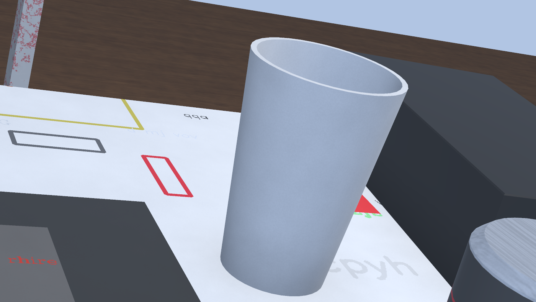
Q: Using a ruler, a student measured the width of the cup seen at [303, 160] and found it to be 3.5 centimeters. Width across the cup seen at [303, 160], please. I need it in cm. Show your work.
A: Real size ≈ 3.5 cm, as given
No estimate is needed, so the answer is 3.5 cm.
